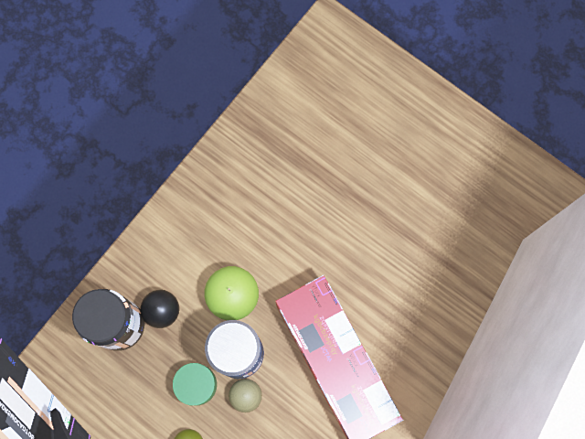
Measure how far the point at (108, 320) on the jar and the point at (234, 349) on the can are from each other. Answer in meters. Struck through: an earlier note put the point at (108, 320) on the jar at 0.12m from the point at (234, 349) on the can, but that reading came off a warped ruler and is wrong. 0.154m
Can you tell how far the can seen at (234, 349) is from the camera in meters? 1.047m
